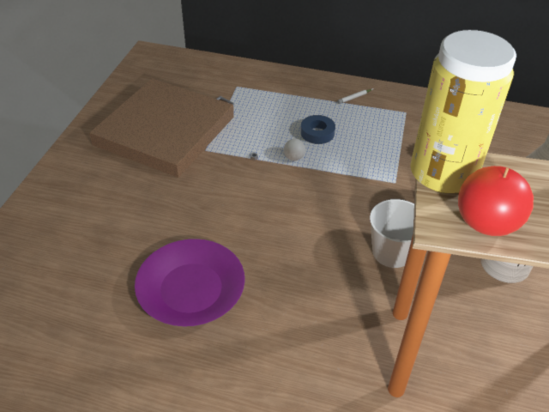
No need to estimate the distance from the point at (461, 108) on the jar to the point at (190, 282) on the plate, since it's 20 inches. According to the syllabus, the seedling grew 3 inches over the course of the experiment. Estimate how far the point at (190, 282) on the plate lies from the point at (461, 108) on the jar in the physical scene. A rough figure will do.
20 inches
